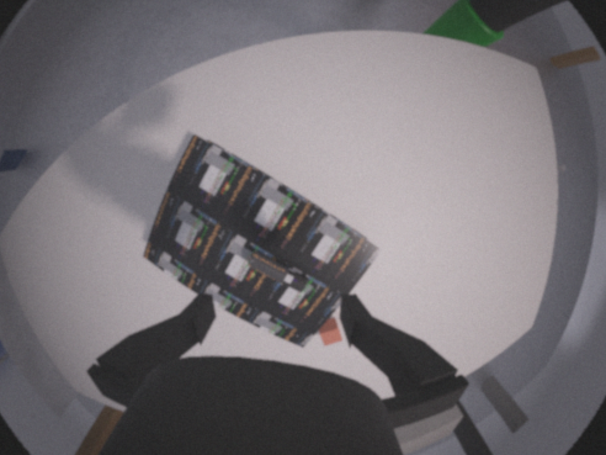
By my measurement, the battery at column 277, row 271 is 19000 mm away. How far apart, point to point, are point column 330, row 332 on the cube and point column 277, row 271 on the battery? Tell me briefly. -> Roughly 104 mm.
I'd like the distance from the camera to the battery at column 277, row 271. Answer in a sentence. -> About 169 mm, going by the photo. Is 19000 mm a typo?
